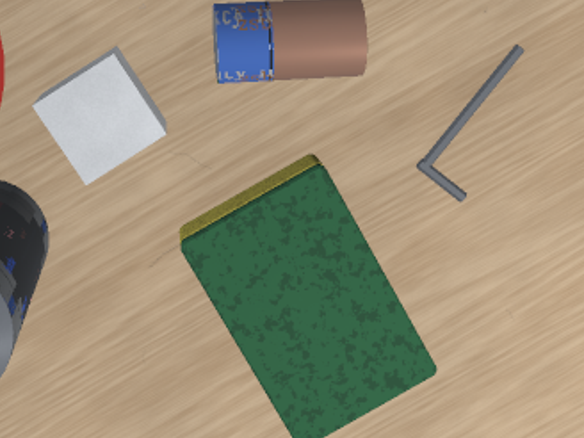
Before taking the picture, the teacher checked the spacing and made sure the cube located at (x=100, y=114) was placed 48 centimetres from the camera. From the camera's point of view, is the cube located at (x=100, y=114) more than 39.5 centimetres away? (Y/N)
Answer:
Y
